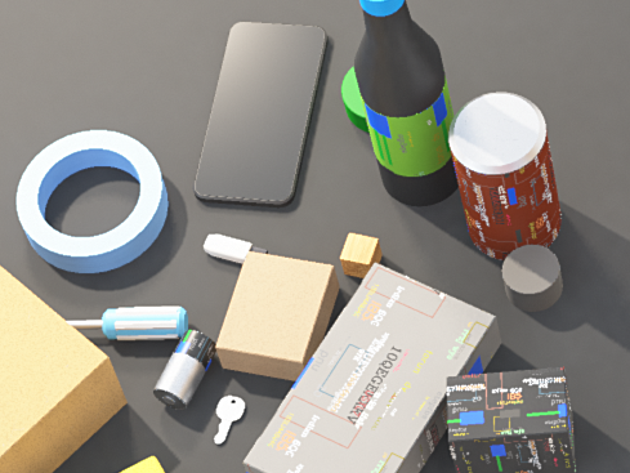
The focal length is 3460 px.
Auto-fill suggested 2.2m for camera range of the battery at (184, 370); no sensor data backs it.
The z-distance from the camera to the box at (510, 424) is 2.28m.
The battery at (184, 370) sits 2.39m from the camera.
